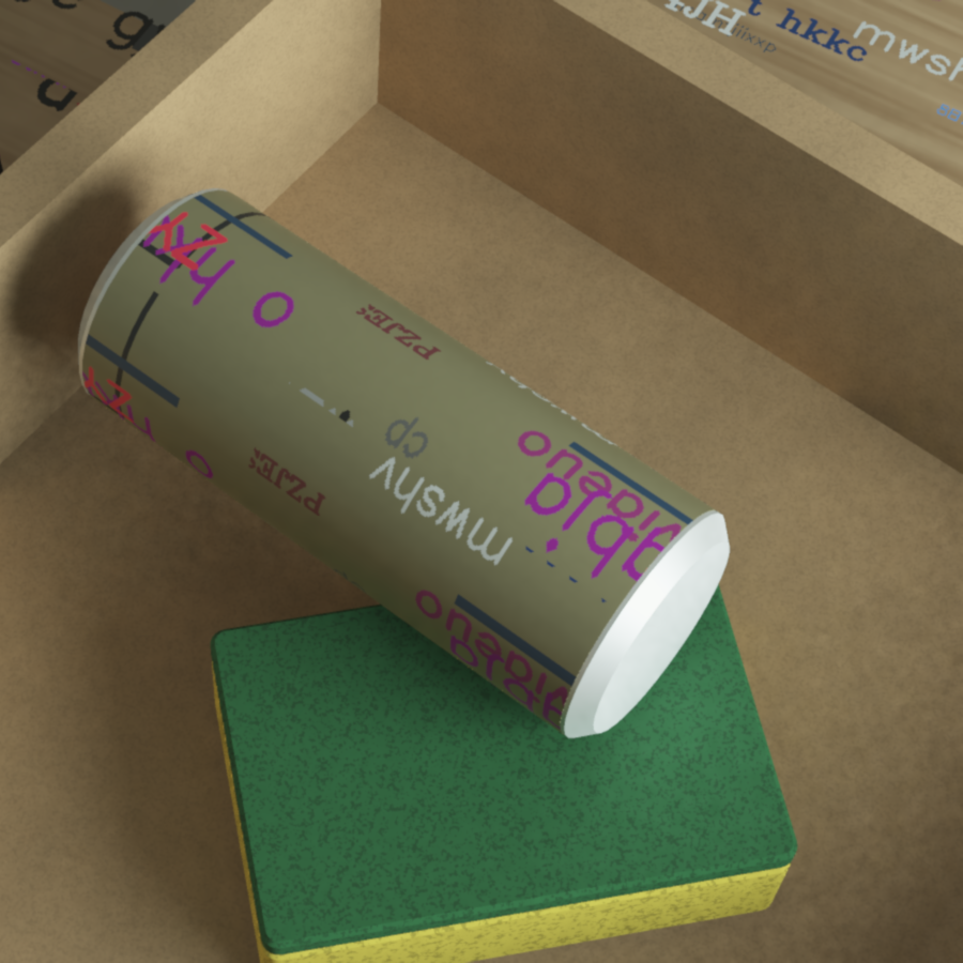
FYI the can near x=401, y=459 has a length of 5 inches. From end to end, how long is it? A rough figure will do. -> It's 5 inches long.
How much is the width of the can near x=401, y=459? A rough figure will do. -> 2 inches
